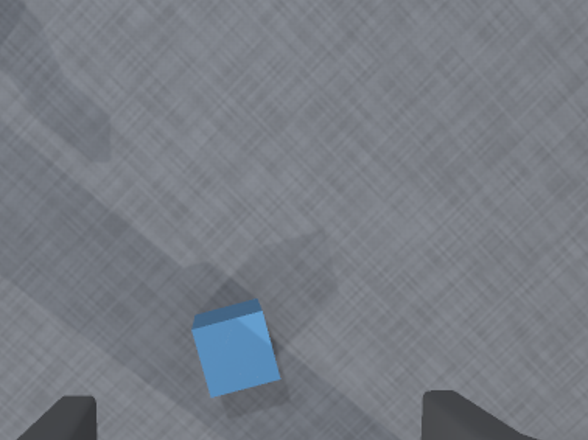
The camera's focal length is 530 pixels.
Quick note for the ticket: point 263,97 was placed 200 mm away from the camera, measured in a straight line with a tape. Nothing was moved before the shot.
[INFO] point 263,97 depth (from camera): 200 mm
